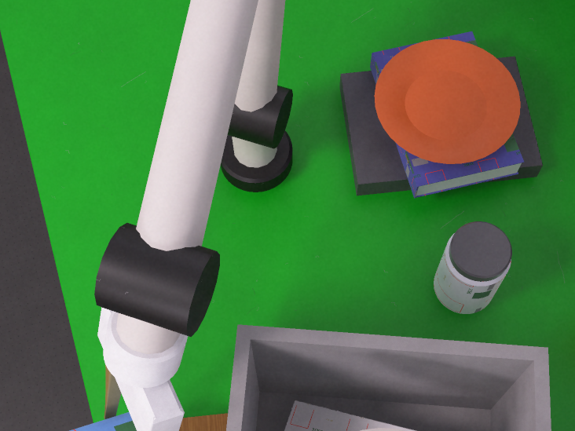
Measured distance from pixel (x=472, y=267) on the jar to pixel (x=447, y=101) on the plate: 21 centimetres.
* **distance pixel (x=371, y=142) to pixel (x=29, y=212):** 106.9 centimetres
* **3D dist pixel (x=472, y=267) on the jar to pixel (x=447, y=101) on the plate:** 21 centimetres
